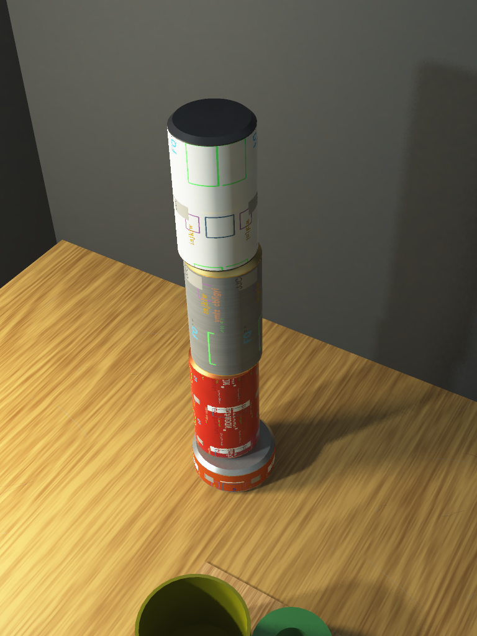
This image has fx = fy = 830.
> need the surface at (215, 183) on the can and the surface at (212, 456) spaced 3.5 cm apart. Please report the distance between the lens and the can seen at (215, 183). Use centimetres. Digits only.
60.8
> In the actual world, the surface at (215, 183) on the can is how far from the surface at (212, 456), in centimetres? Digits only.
33.1
